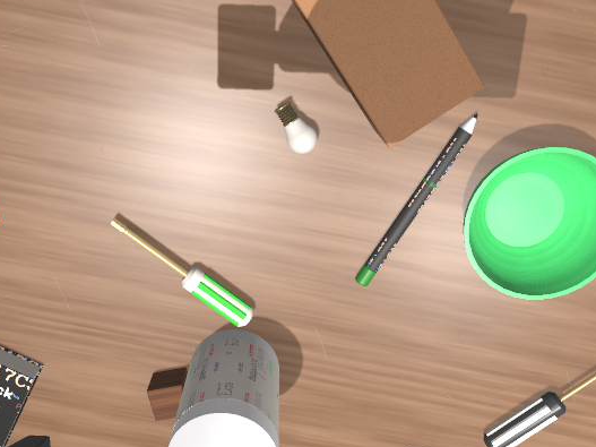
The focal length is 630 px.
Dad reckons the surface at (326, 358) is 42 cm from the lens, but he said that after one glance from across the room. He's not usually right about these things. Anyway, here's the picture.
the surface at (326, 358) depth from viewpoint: 47 cm
